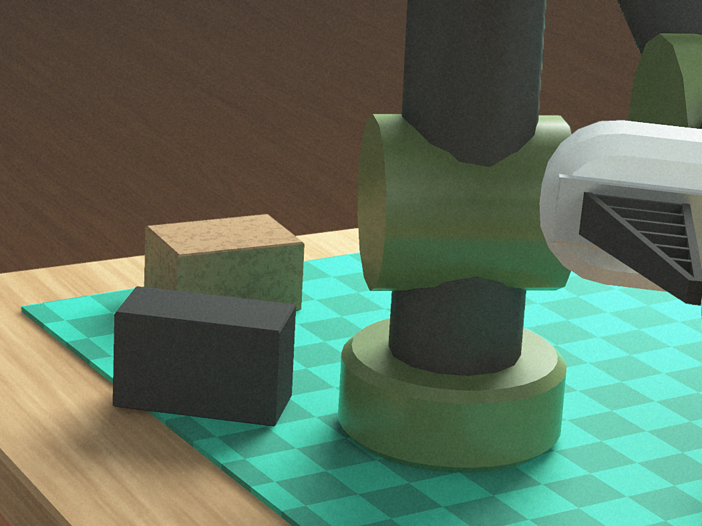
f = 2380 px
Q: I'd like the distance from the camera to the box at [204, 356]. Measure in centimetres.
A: 96.4 centimetres
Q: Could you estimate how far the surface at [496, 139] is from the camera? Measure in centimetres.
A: 91.1 centimetres
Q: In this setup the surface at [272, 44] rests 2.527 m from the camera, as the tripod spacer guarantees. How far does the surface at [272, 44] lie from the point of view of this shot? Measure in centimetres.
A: 252.7 centimetres
